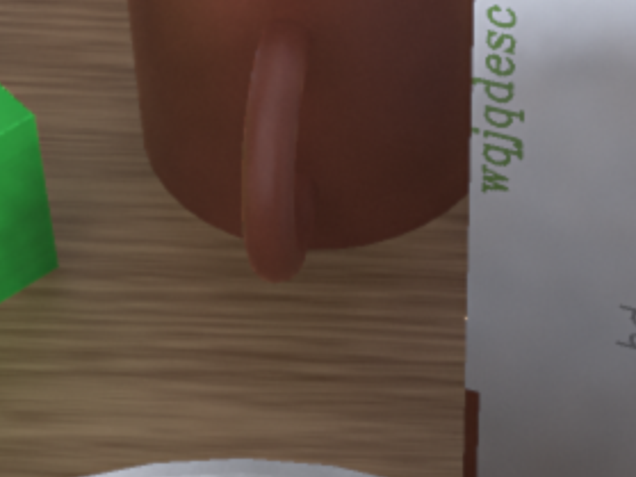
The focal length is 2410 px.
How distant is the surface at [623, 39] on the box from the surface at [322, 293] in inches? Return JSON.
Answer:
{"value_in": 5.9}
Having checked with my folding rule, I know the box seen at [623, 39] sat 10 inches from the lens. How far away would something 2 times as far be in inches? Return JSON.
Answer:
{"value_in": 20}
